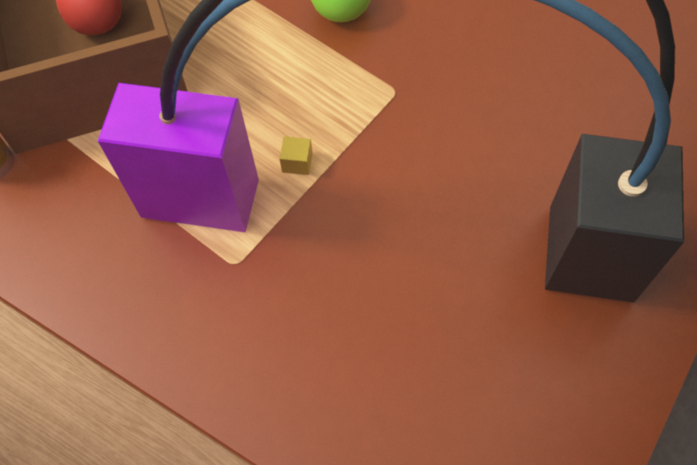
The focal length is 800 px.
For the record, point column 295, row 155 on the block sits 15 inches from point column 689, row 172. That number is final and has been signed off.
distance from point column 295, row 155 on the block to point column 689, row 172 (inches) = 15
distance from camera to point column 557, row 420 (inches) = 27
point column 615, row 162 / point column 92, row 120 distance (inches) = 19
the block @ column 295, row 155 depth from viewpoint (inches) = 30
